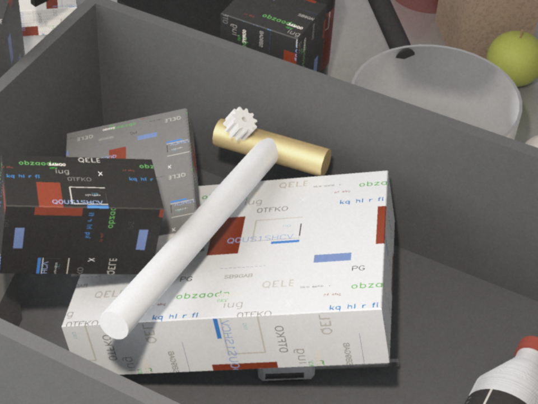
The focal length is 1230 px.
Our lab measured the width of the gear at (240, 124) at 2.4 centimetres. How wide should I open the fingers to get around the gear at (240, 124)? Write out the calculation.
True size = 2.4 cm (given)
No estimate is needed, so the answer is 2.4 cm.
